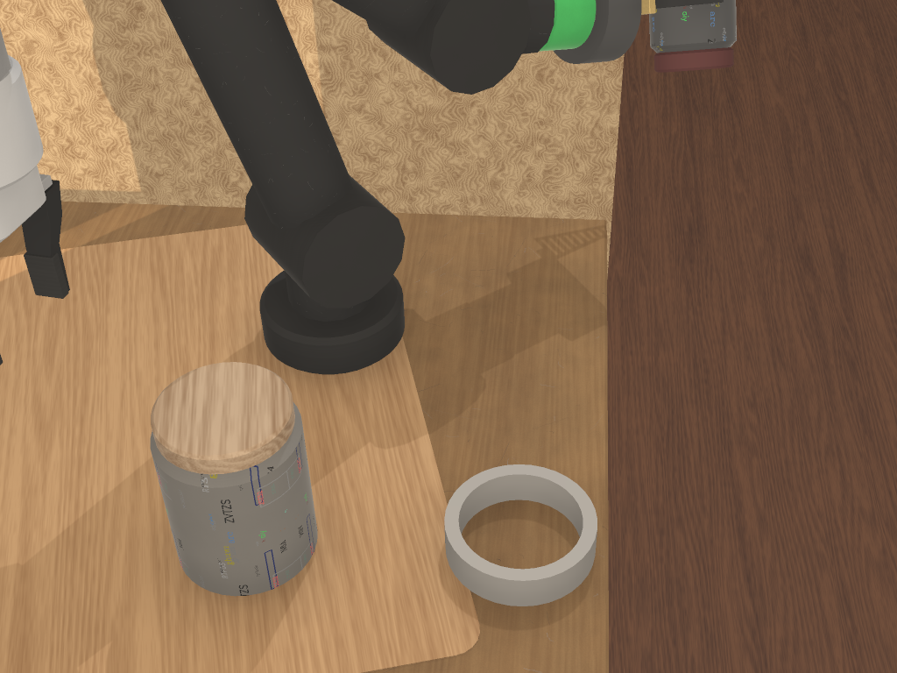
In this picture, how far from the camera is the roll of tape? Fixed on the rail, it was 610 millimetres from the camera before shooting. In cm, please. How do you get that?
Depth = 61.0 cm (given)
No estimate is needed, so the answer is 61.0 cm.
